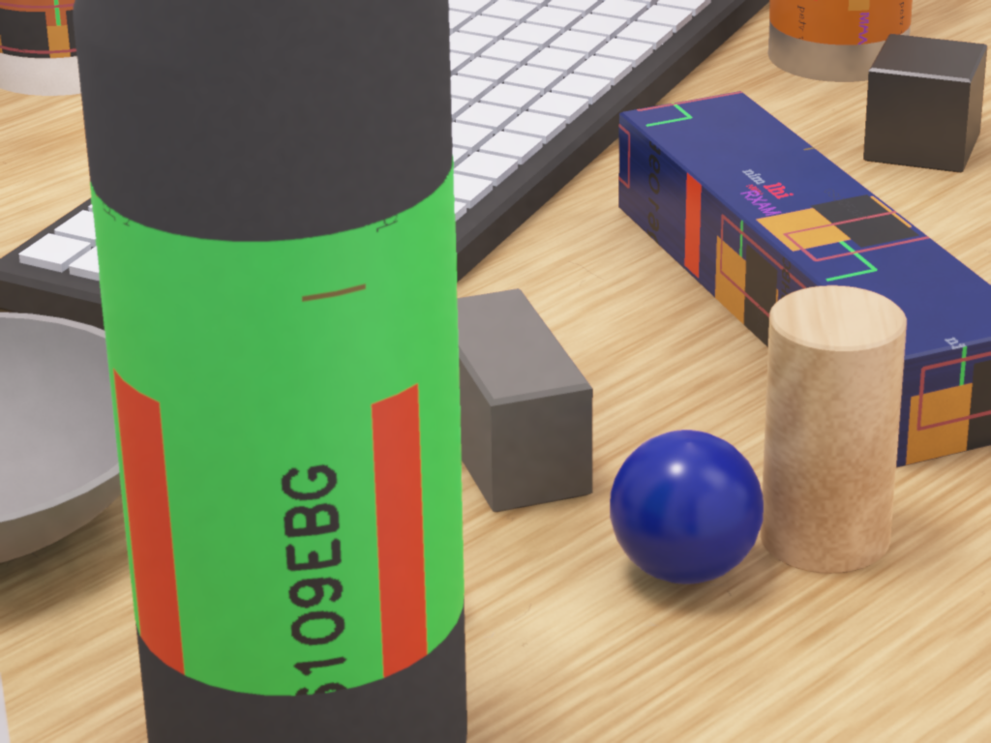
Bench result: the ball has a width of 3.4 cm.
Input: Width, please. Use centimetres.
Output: 3.4 cm.
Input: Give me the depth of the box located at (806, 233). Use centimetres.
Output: 65.5 cm.
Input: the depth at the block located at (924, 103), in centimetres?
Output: 75.3 cm.
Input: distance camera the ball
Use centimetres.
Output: 54.8 cm.
